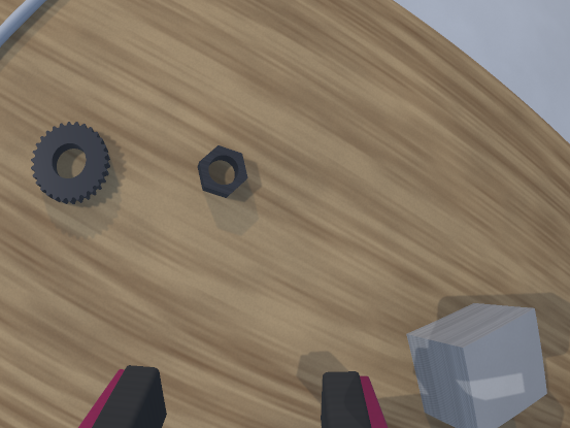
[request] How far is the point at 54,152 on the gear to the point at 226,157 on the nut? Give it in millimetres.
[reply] ~63 millimeters
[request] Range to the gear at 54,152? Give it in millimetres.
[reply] ~142 millimeters
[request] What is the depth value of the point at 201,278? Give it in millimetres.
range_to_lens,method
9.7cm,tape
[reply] 97 millimeters
